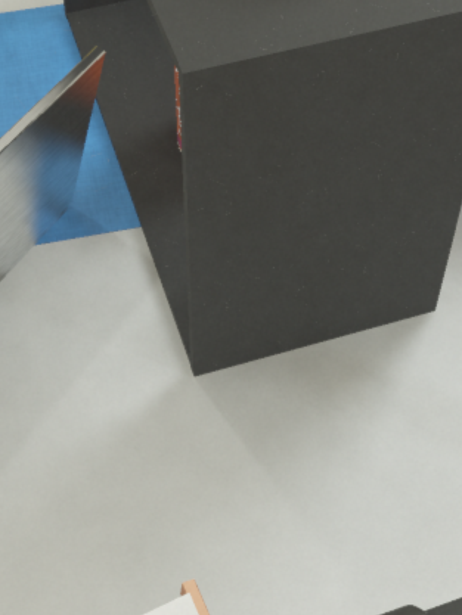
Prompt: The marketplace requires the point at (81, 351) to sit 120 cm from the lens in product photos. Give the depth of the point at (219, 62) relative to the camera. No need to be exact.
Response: 63 cm

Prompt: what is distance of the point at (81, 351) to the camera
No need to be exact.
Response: 90 cm

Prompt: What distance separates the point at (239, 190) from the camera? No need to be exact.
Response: 72 cm

